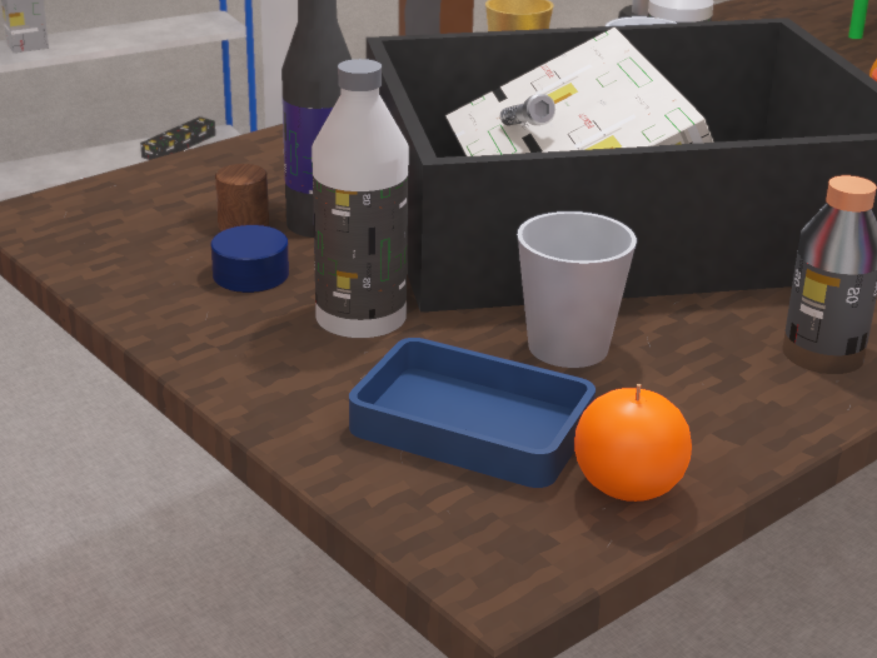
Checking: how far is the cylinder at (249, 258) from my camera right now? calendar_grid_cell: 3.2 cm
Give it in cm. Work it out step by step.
True size ≈ 5.9 cm
Edges: (212, 258), (288, 258)
Size in the image = 288 − 212 = 76 px
Focal length ≈ 1370 px
Depth = focal length × true size / size in the image = 1370 × 5.9 / 76 = 106.4 cm
